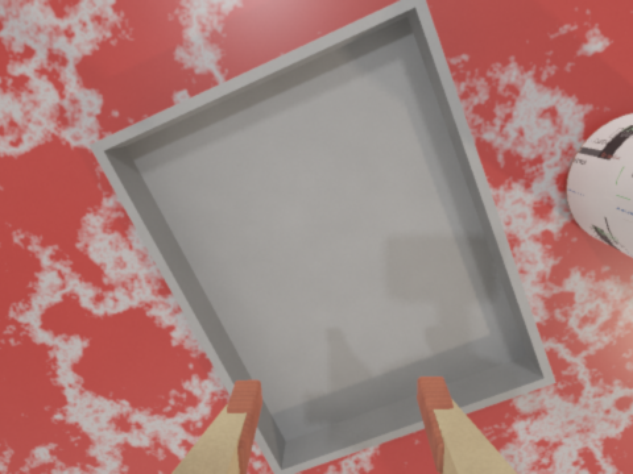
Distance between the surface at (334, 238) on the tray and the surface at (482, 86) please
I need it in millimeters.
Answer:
approximately 104 mm
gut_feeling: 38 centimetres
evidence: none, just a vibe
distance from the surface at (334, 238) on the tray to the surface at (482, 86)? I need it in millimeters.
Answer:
approximately 104 mm
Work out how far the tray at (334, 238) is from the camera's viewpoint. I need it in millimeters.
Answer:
approximately 244 mm
